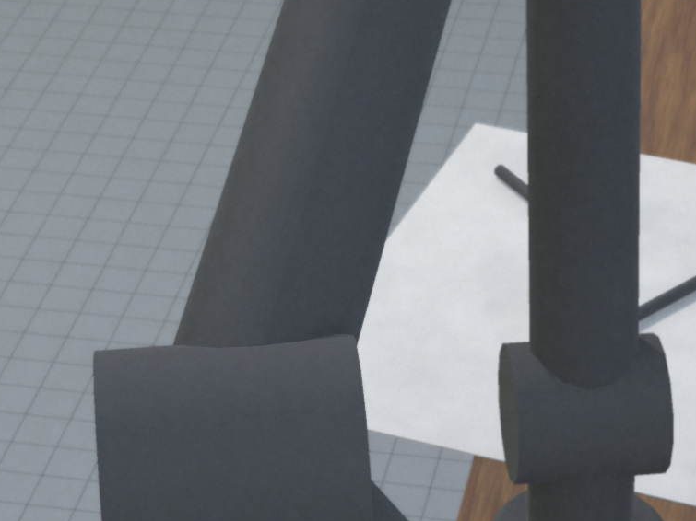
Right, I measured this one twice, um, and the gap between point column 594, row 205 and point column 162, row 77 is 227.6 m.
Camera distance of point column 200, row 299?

approx. 59.9 cm

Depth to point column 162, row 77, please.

approx. 318.8 cm

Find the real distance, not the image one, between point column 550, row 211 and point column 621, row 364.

approx. 7 cm

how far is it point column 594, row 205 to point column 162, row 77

227.6 m can't be right. It looks like about 227.6 cm.

